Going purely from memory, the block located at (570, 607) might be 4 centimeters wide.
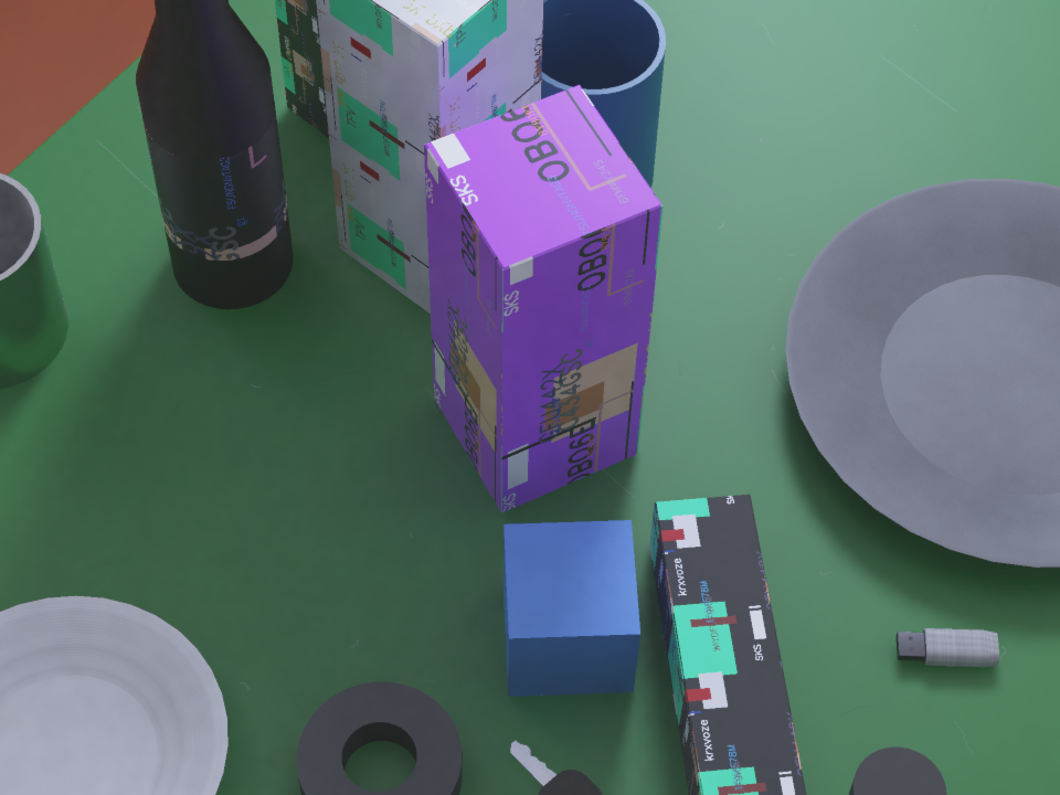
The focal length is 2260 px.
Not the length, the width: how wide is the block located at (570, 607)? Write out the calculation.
Distance from the camera ≈ 95.9 cm
Edges: (505, 610), (637, 605)
Span in pixels = √((637 − 505)² + (610 − 605)²) = 132 px
Physical span = distance from the camera × span in pixels ÷ focal length = 95.9 × 132 ÷ 2260 = 5.6 cm
